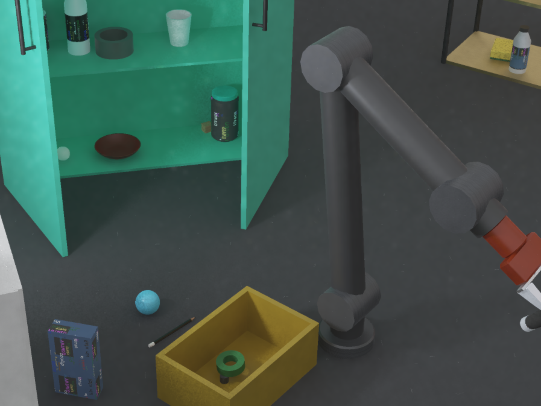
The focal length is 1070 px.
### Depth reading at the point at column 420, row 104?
3.36 meters

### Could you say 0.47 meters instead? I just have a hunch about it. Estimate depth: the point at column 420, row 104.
3.36 meters

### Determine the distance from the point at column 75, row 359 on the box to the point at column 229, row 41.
1.13 meters

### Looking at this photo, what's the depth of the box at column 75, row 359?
2.2 meters

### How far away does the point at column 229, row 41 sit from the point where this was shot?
2.97 meters

